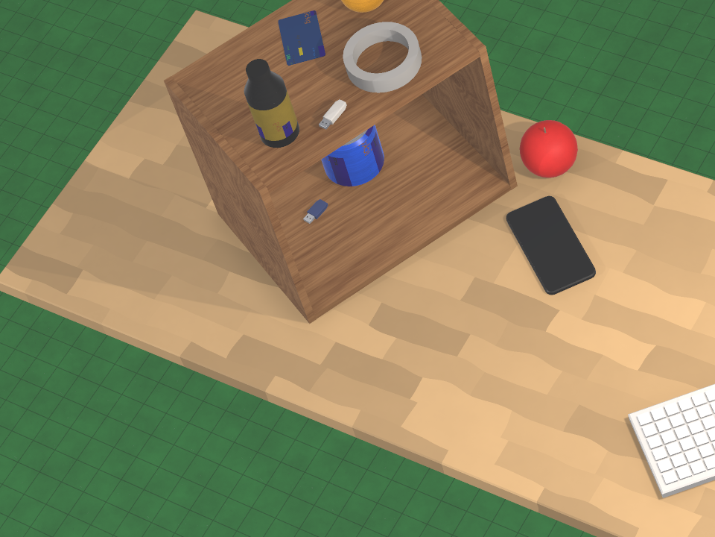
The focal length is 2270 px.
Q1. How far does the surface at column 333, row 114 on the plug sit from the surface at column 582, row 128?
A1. roughly 1.52 meters

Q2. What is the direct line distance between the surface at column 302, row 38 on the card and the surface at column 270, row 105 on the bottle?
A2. roughly 0.2 meters

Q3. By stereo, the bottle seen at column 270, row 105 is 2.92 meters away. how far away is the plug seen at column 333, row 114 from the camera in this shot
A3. roughly 2.99 meters

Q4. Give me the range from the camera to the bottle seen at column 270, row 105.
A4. 2.92 meters

